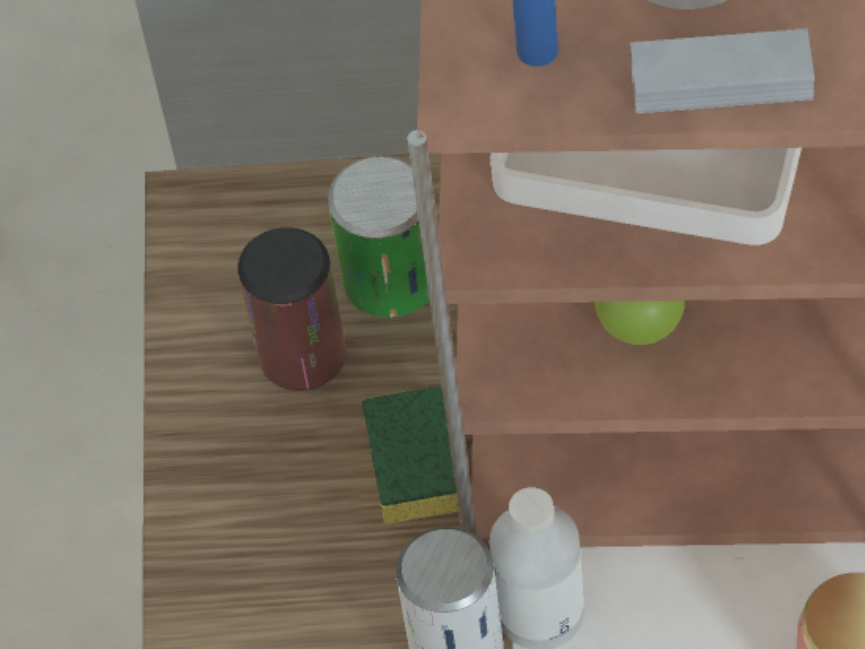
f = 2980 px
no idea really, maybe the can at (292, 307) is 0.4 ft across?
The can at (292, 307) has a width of 0.2 ft.
